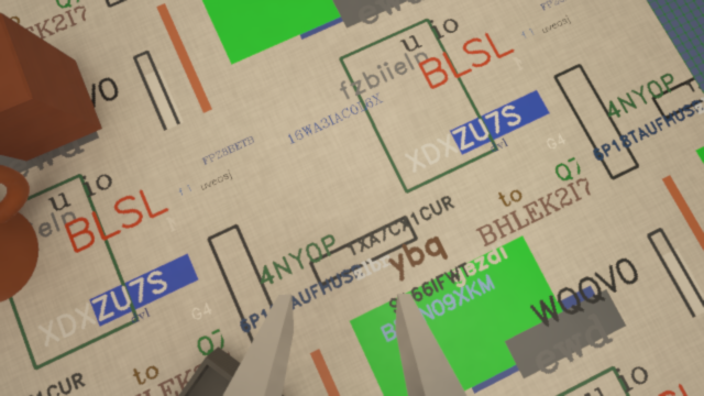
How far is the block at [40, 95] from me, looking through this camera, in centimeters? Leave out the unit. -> 19
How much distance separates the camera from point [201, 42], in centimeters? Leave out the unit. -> 24
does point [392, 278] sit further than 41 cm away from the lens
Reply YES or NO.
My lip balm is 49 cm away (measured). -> NO.
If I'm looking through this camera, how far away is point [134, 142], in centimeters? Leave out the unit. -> 24
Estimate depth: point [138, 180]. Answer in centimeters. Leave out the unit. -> 23
